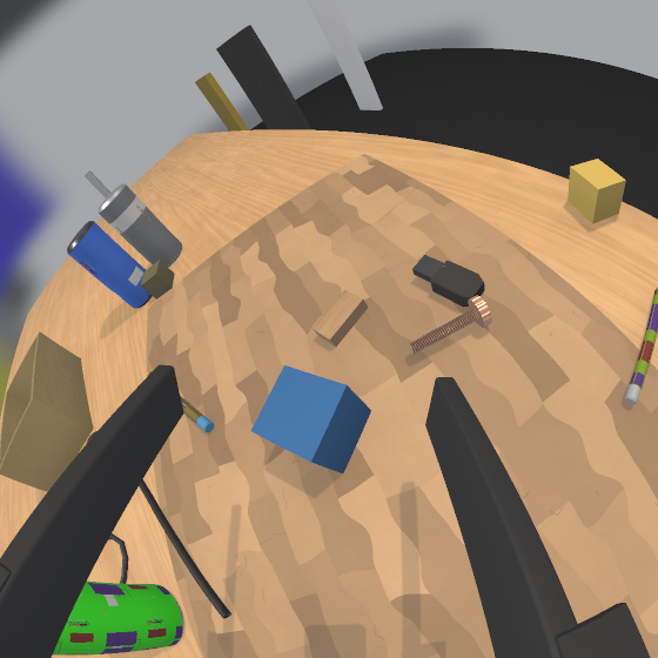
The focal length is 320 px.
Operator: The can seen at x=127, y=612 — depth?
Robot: Estimated at 115 millimetres.
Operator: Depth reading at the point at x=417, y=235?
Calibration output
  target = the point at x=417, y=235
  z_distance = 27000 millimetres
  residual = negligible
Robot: 27000 millimetres can't be right. It looks like about 247 millimetres.
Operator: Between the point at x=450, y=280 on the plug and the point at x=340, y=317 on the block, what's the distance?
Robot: approx 78 millimetres
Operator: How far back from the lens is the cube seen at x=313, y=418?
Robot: That's 153 millimetres.
